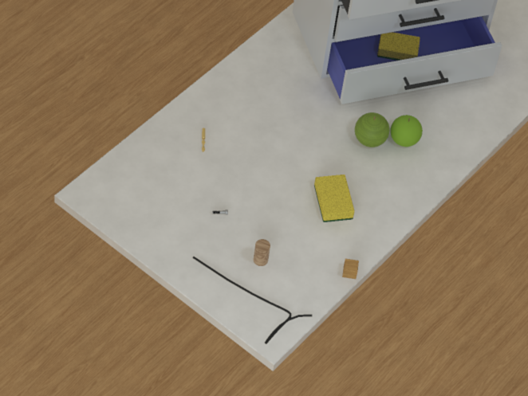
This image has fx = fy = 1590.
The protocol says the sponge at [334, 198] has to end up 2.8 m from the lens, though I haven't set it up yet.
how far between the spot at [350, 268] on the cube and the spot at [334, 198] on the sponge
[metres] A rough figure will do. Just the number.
0.2

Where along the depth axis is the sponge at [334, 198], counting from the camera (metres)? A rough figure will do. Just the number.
3.6

